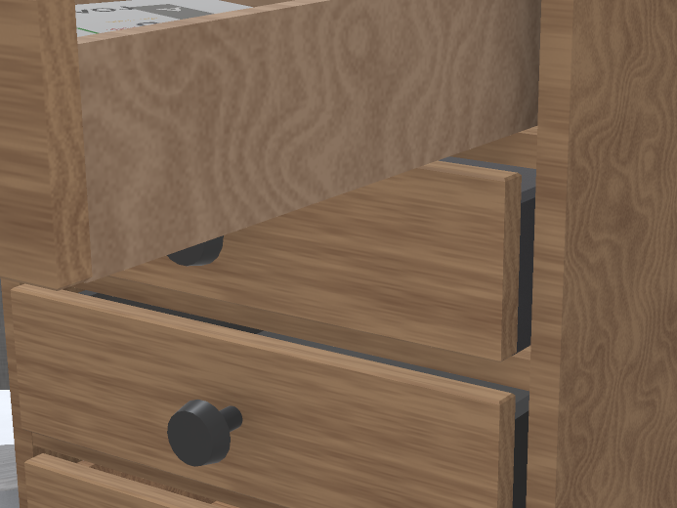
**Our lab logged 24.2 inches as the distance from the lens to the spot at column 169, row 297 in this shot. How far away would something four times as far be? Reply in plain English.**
Going by the figure you gave, it's 96.8 inches.

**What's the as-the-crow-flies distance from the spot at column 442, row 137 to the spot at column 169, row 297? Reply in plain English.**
I get 7.2 inches.

